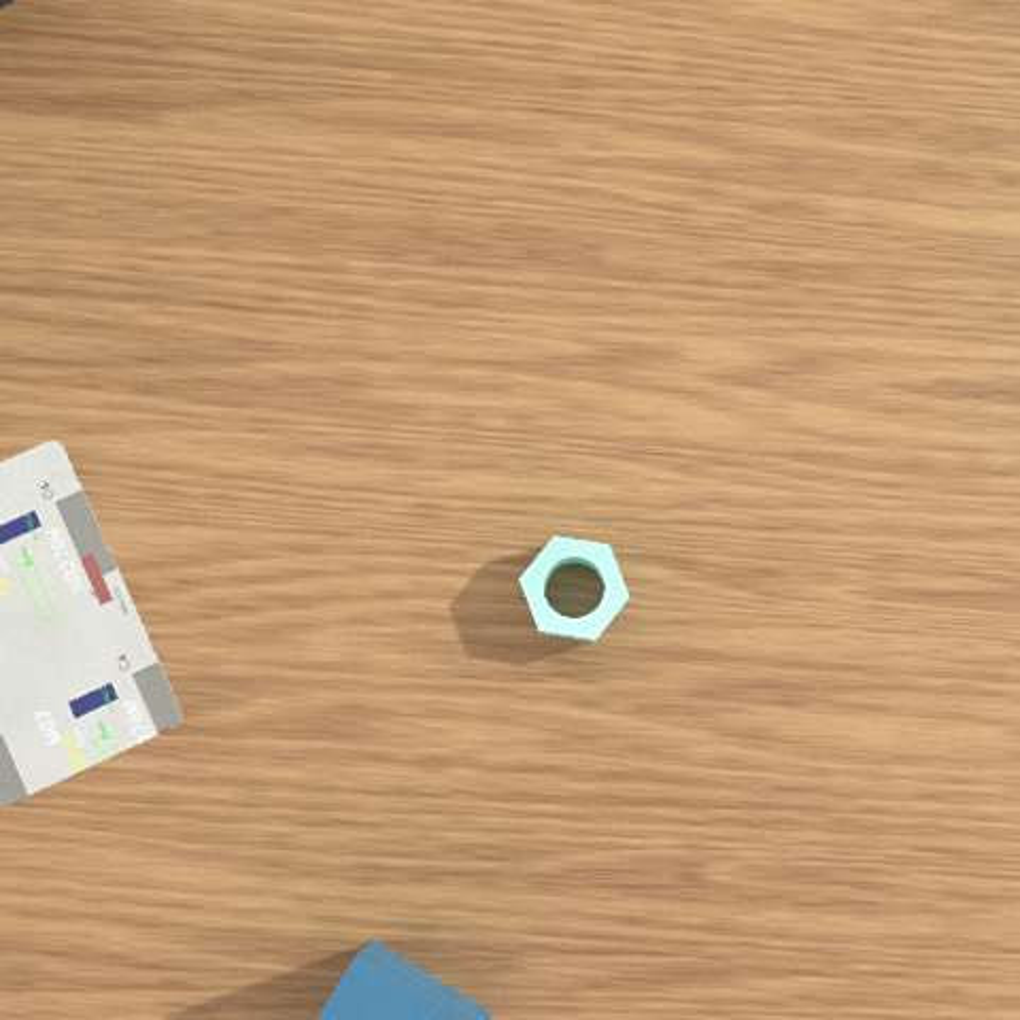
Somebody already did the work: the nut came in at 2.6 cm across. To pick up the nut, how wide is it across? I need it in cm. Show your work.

True span ≈ 2.6 cm, as given
There's nothing to calculate: the width is 2.6 cm.
